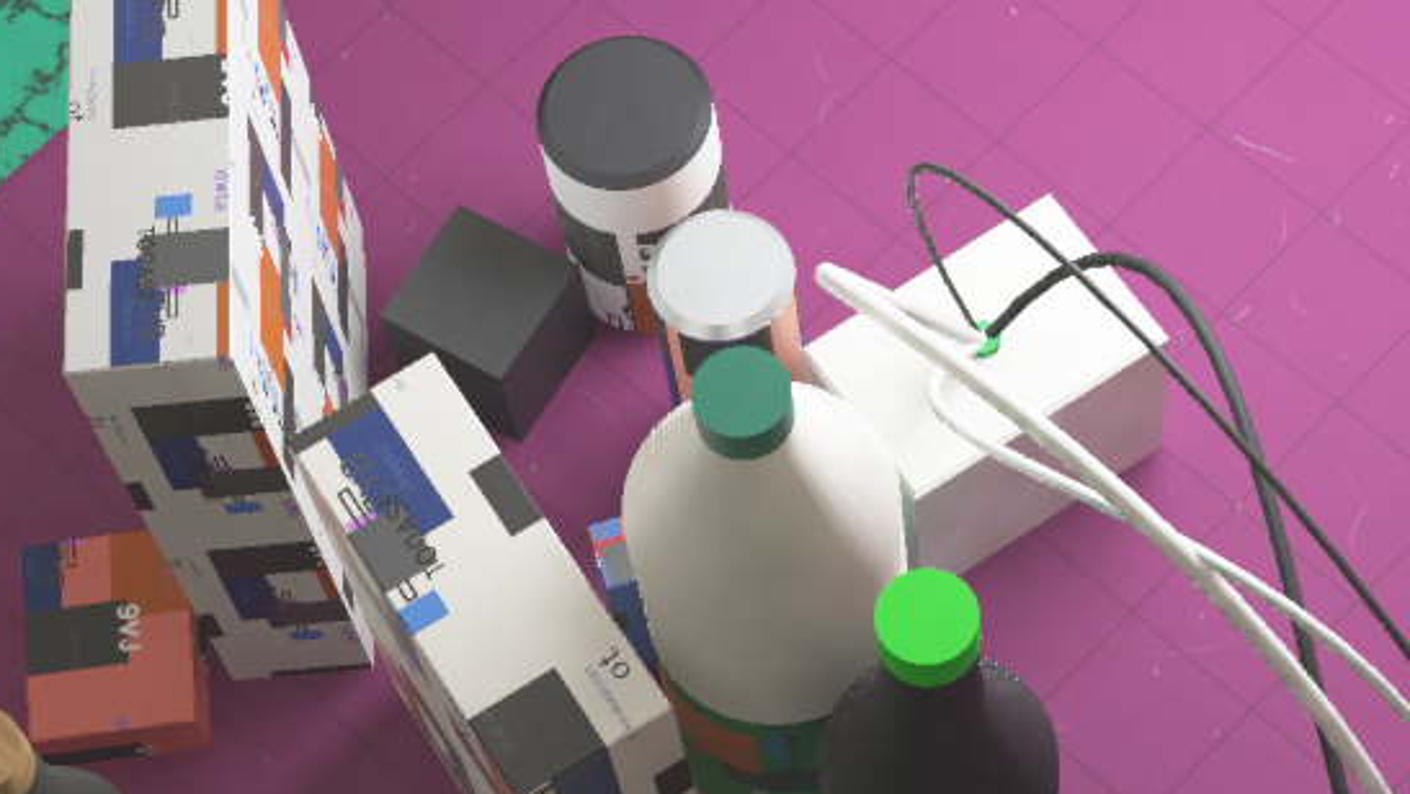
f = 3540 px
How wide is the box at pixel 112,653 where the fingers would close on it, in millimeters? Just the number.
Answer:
68
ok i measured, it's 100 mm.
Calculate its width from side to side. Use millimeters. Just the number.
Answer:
100
